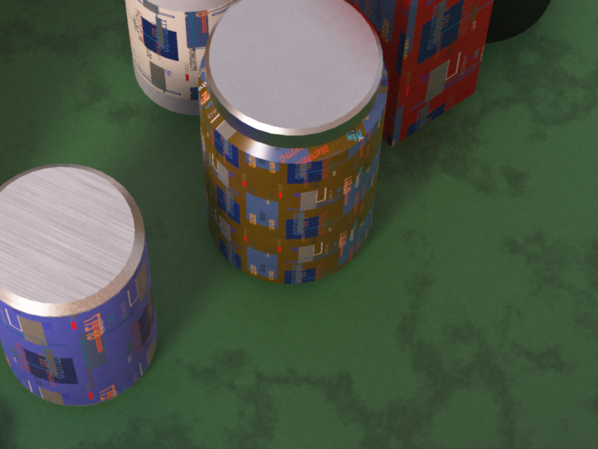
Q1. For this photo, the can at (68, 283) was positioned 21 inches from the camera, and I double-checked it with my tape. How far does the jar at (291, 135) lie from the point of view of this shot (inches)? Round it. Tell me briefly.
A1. 21 inches.

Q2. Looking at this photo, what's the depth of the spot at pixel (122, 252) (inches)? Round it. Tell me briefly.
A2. 21 inches.

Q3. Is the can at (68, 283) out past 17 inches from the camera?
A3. yes

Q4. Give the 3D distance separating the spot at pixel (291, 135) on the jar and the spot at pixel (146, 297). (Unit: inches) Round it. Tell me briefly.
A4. 3 inches

